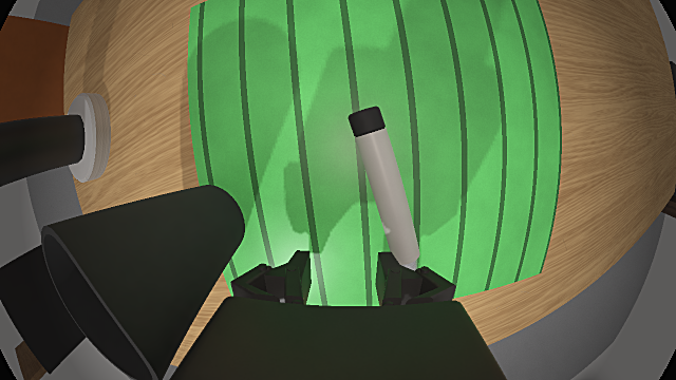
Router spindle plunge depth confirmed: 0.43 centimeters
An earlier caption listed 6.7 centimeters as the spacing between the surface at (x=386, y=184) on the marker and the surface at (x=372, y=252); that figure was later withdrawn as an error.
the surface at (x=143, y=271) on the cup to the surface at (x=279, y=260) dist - 10.5 centimeters
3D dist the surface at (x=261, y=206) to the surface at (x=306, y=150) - 4.7 centimeters
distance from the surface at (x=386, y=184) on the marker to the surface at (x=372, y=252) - 5.3 centimeters
